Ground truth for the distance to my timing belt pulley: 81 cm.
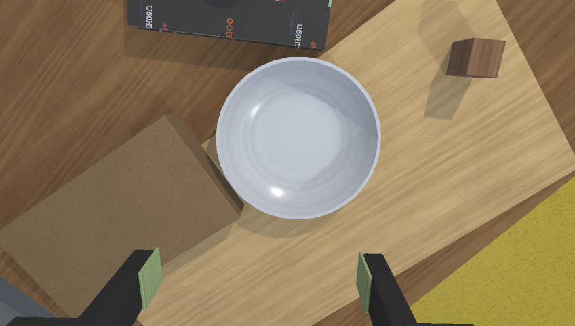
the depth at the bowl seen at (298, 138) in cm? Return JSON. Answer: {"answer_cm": 32}
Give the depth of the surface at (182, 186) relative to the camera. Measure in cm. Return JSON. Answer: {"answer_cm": 30.2}
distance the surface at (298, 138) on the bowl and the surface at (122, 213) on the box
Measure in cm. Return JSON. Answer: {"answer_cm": 18.4}
